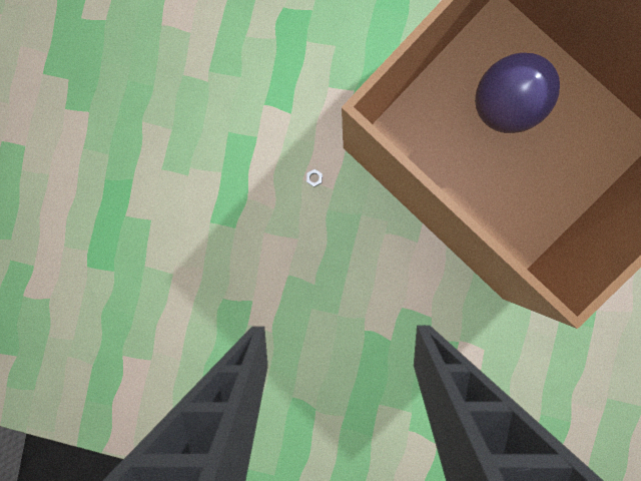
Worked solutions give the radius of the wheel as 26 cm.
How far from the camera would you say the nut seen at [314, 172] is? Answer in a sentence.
Measured from the camera, the nut seen at [314, 172] is 24.2 cm away.
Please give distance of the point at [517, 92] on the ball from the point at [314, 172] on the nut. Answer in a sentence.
The point at [517, 92] on the ball and the point at [314, 172] on the nut are 12.1 cm apart.
